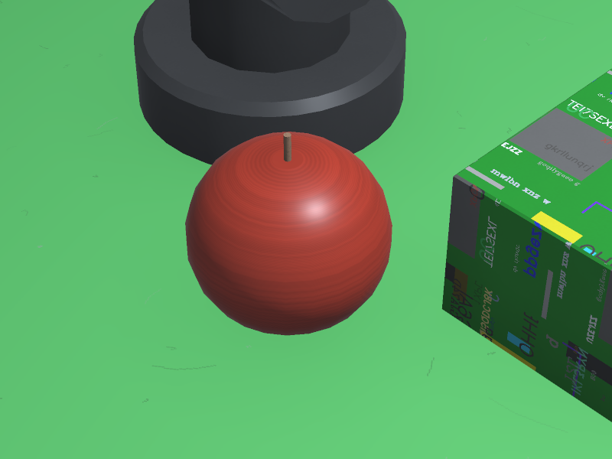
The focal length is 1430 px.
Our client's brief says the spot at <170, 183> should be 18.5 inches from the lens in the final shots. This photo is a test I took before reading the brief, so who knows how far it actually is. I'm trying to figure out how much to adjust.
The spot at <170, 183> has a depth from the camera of 22.2 inches.
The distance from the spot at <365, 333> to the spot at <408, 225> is 2.4 inches.
